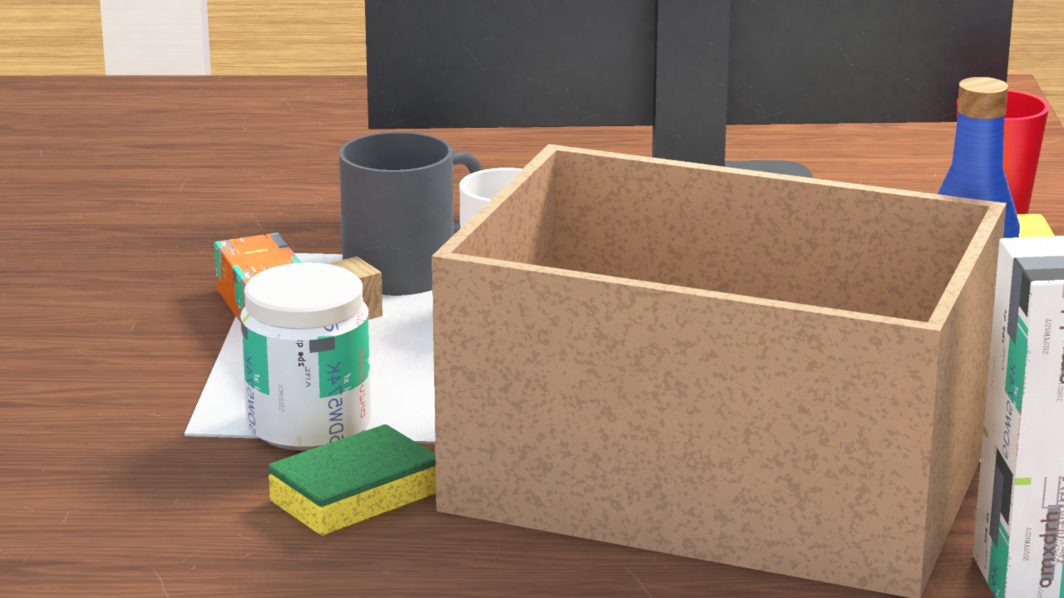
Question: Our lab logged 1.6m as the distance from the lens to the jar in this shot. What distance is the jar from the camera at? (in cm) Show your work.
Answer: Depth = 160.0 cm (as stated)
No estimate is needed, so the answer is 160.0 cm.
